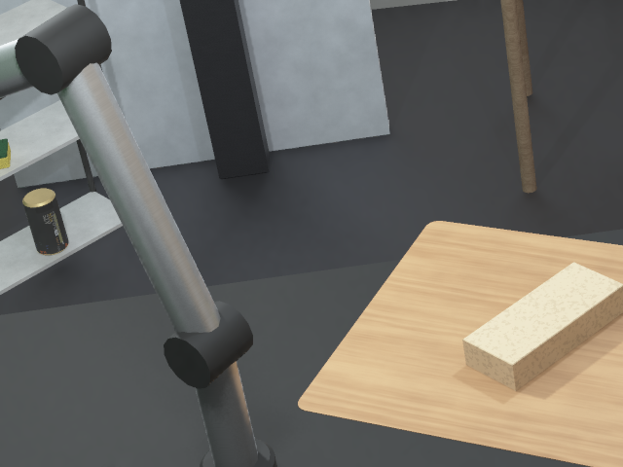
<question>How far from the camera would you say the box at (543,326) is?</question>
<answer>1.7 meters</answer>
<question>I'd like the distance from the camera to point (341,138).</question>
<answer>3.8 meters</answer>
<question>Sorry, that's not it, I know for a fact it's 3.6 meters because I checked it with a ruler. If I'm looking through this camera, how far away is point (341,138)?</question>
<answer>3.6 meters</answer>
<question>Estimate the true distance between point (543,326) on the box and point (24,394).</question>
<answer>0.5 meters</answer>
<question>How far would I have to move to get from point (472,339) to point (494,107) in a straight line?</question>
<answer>2 meters</answer>
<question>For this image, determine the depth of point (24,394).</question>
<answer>1.8 meters</answer>
